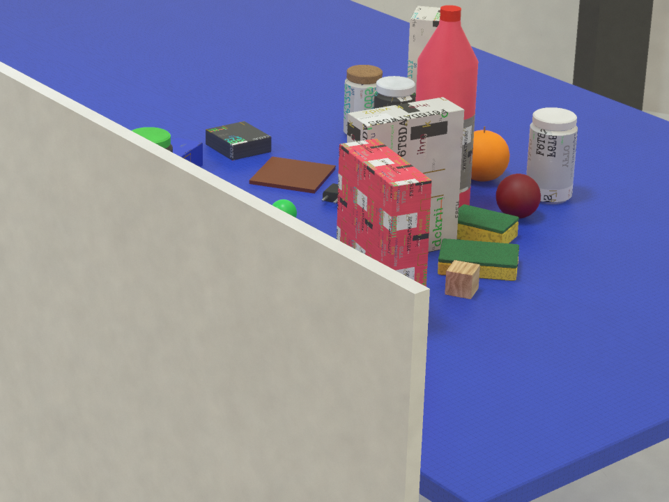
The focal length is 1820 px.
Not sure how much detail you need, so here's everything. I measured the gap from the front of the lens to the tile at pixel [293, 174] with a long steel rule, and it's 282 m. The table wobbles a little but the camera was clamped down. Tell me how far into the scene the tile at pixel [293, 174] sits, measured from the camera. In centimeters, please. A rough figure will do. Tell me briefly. That 282 m doesn't fit this picture. I'd estimate 282 cm.
